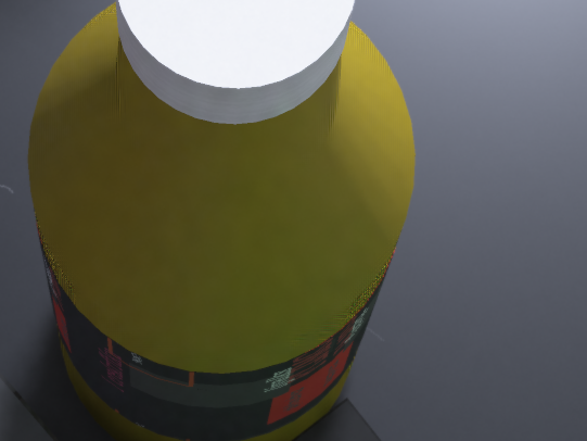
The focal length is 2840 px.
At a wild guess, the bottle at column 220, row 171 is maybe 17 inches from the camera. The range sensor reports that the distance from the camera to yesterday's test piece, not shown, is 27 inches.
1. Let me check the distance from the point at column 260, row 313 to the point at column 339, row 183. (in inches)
1.1 inches
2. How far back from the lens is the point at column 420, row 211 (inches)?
22.9 inches
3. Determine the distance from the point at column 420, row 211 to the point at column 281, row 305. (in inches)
6.2 inches
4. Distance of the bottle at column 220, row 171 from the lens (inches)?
15.2 inches
